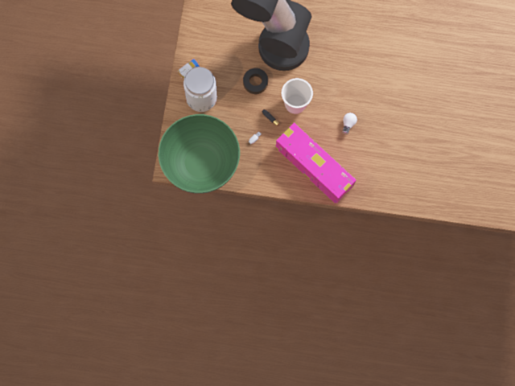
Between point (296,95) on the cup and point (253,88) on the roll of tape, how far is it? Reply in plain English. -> Close to 0.11 metres.
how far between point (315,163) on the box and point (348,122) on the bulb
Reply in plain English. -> The distance is about 0.15 metres.
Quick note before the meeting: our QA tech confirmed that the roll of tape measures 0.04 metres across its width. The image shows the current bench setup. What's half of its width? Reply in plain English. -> That would be 0.02 metres.
